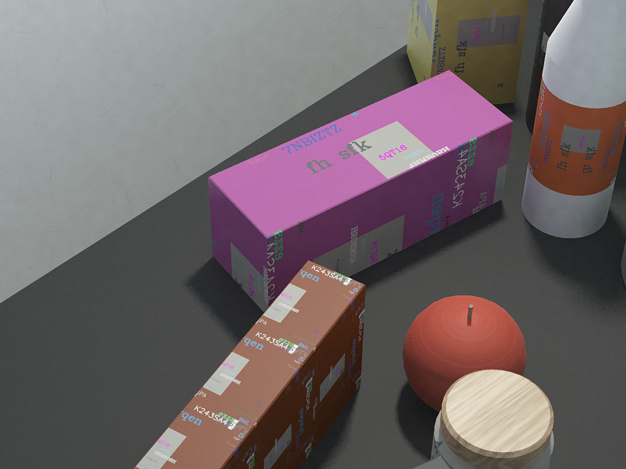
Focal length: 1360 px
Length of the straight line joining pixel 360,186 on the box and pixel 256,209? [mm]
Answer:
69 mm
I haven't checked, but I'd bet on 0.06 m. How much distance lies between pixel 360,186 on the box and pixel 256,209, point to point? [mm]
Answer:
69 mm
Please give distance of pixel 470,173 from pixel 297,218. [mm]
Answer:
143 mm
